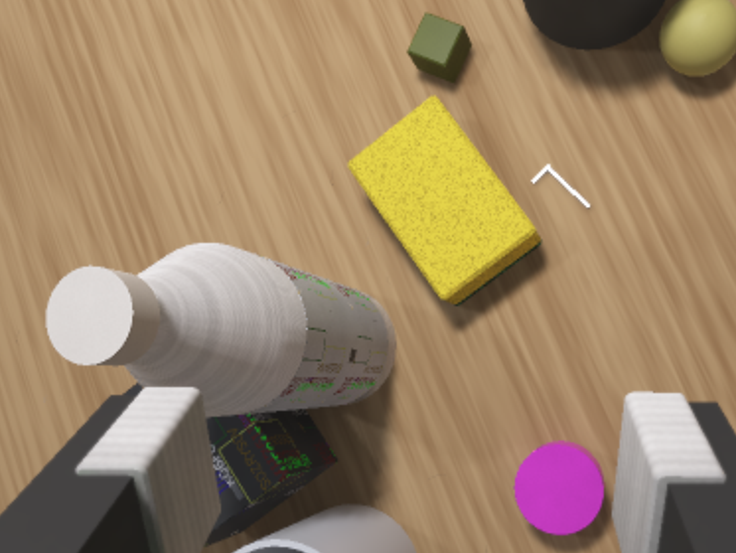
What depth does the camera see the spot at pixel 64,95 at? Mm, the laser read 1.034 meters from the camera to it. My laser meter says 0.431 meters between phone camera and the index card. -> Depth: 1.034 meters.
